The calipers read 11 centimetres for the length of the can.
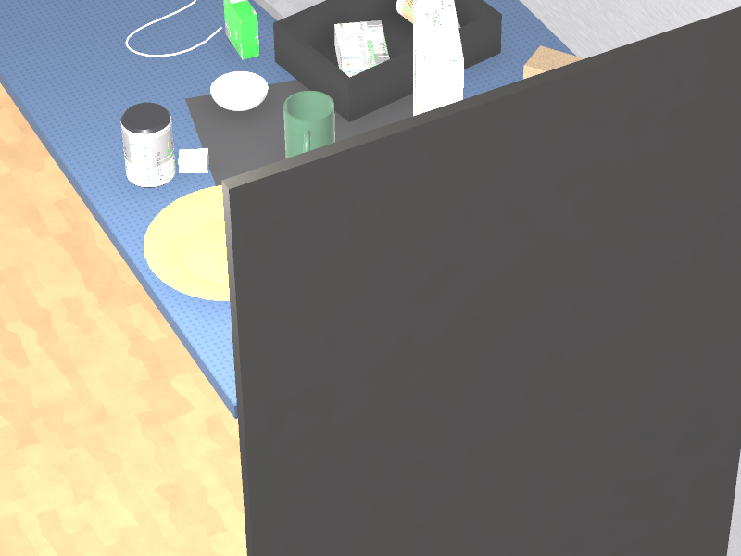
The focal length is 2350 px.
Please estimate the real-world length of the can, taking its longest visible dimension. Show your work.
Actual span = 11.0 cm, as given
Answer: 11.0 cm
